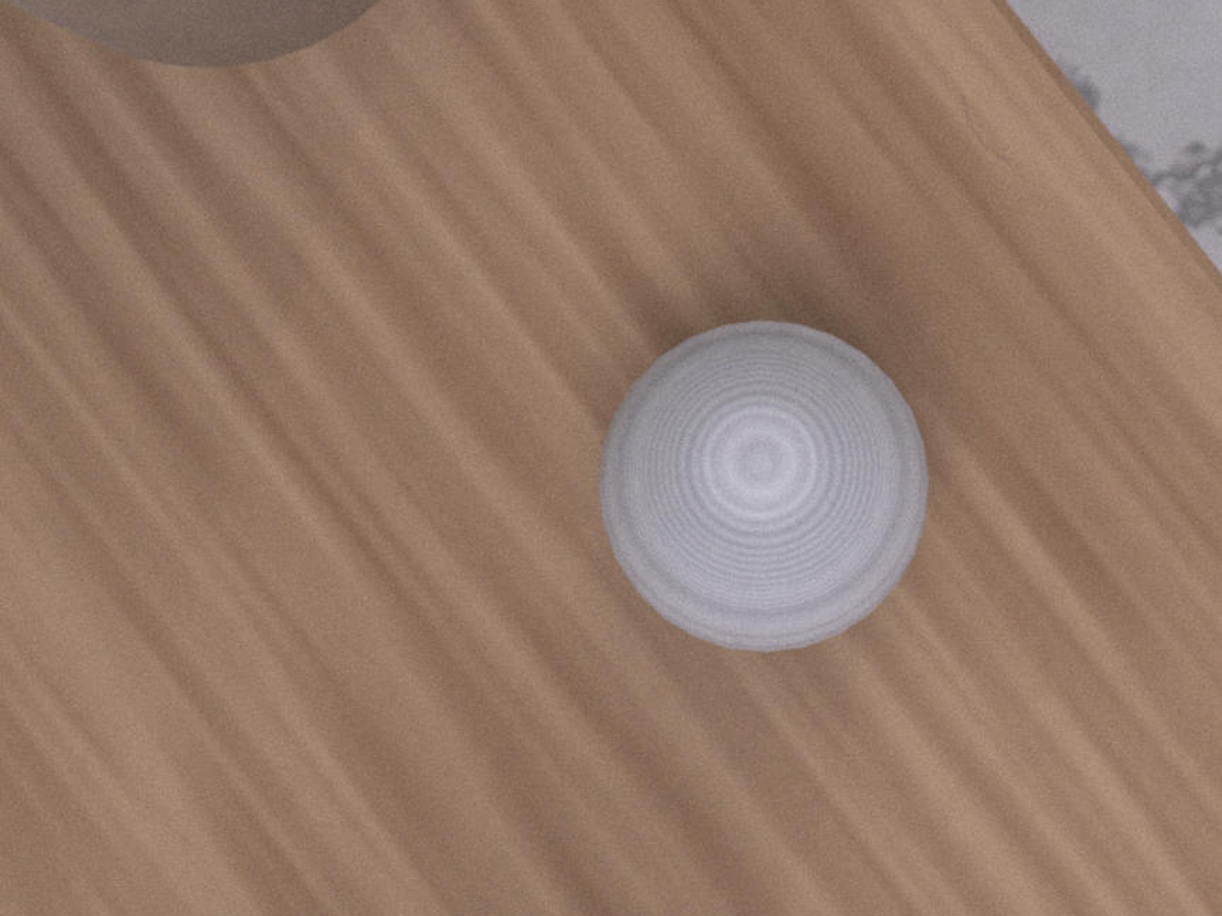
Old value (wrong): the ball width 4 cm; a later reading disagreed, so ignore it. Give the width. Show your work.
Distance from the camera ~ 45.8 cm
Edge pixels: (608, 434), (918, 537)
Span in pixels = sqrt((918 - 608)**2 + (537 - 434)**2) = 327 px
Focal length ~ 3860 px
True span = distance from the camera * span in pixels / focal length = 45.8 * 327 / 3860 = 3.9 cm
